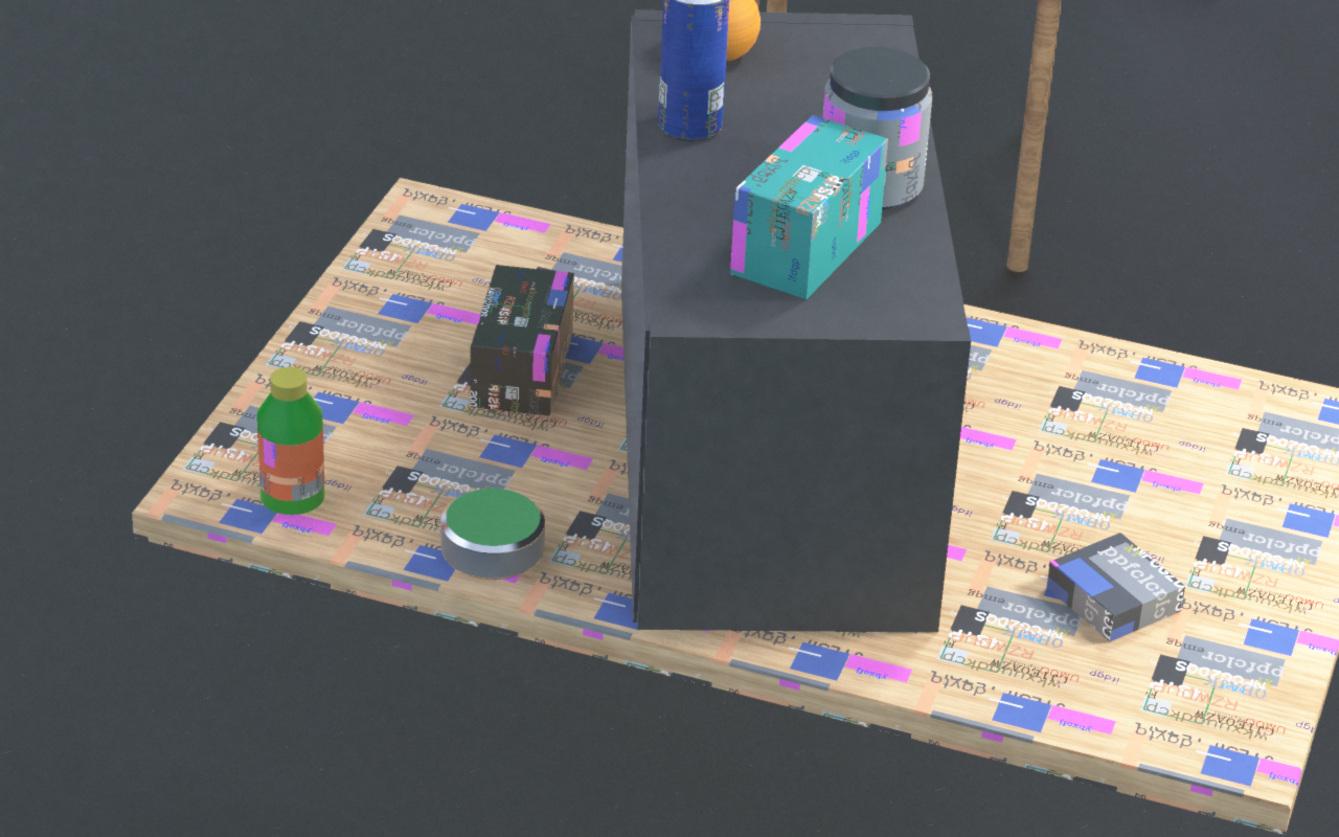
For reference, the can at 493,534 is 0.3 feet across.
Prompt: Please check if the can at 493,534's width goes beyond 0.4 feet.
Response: no

